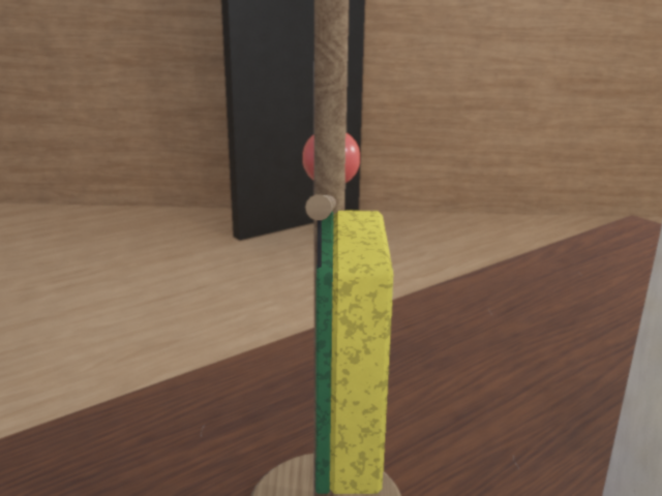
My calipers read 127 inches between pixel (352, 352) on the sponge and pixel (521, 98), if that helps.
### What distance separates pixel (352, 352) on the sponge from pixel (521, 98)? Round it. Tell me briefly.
Based on your figure, 127 inches.

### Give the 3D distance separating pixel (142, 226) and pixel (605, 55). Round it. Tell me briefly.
97 inches

